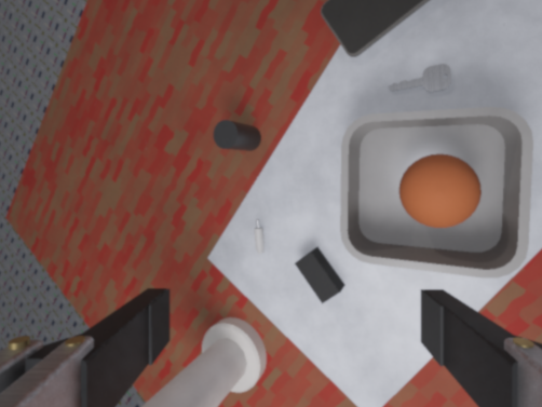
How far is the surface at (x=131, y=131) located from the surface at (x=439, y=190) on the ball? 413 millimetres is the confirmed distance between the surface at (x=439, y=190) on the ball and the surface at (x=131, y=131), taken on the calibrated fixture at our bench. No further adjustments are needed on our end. 413 millimetres.
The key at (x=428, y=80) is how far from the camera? Approximately 280 millimetres.
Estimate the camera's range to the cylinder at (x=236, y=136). Approximately 323 millimetres.
